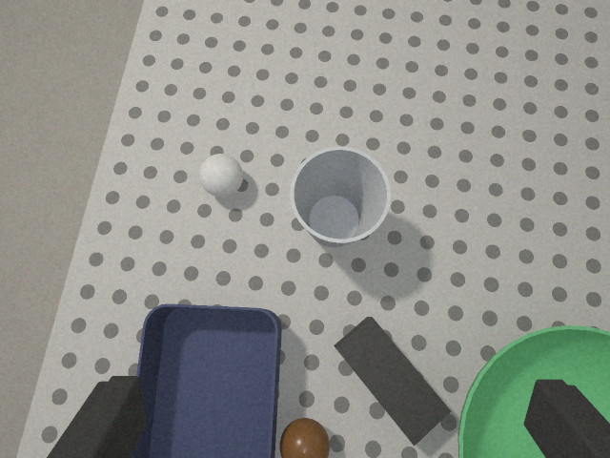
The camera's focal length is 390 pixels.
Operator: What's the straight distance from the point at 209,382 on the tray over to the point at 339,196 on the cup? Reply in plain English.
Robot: Roughly 9 inches.
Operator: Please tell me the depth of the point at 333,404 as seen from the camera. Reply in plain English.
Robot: Roughly 14 inches from the viewpoint.
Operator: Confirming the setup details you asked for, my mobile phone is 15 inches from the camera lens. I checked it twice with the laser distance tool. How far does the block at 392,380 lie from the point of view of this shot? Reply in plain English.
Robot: Close to 13 inches.
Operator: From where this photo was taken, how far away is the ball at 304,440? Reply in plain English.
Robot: About 12 inches.
